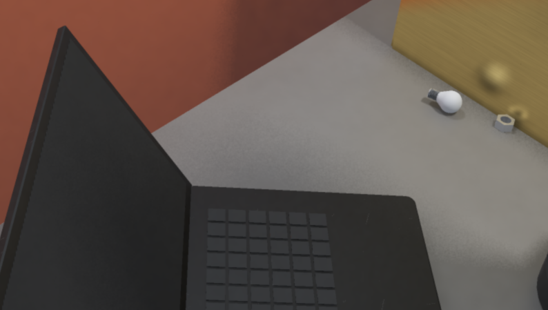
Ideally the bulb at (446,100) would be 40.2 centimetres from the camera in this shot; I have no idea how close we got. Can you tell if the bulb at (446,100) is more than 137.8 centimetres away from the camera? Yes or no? no
